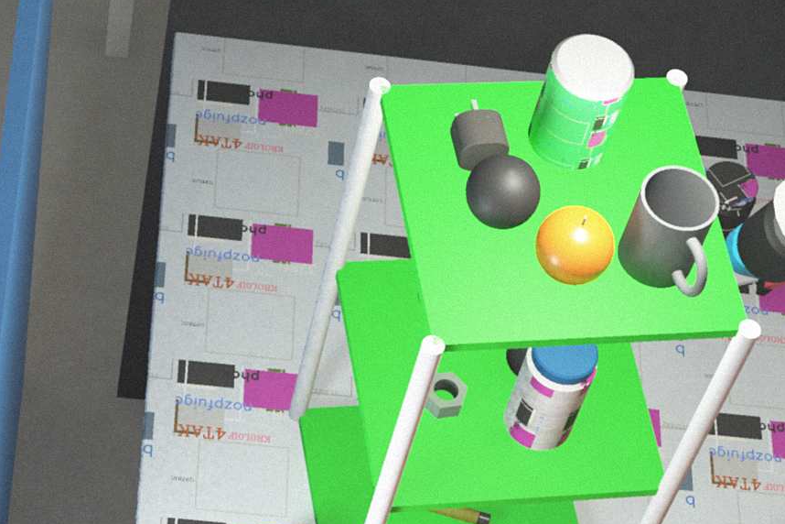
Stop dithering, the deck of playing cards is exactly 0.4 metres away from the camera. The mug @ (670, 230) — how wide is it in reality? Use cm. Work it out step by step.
Distance from the camera ~ 212.4 cm
Edges: (629, 216), (705, 237)
Size in pixels = sqrt((705 - 629)**2 + (237 - 216)**2) = 79 px
Focal length ~ 2470 px
True size = distance from the camera * size in pixels / focal length = 212.4 * 79 / 2470 = 6.8 cm
